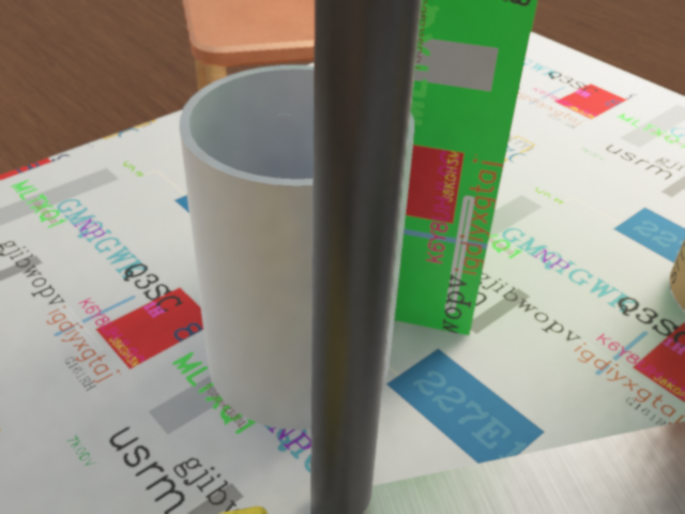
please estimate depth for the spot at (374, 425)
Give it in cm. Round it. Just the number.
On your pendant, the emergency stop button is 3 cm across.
21
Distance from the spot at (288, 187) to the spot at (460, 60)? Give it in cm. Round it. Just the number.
8
